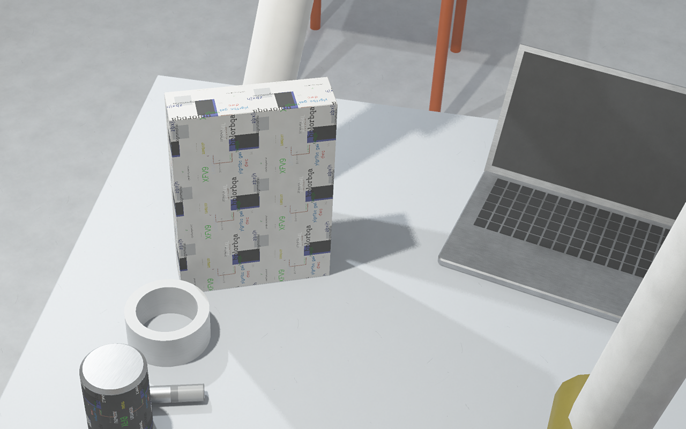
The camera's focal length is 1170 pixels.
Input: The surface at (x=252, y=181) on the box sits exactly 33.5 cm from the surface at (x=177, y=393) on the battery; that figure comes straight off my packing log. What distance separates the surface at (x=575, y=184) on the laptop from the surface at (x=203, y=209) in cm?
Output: The straight-line distance between the surface at (x=575, y=184) on the laptop and the surface at (x=203, y=209) is 70.4 cm.
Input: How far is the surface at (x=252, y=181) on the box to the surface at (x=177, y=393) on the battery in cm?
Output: Measured point to point, the surface at (x=252, y=181) on the box and the surface at (x=177, y=393) on the battery are 33.5 cm apart.
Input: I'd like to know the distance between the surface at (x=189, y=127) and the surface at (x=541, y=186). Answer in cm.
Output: The direct distance between the surface at (x=189, y=127) and the surface at (x=541, y=186) works out to 73 cm.
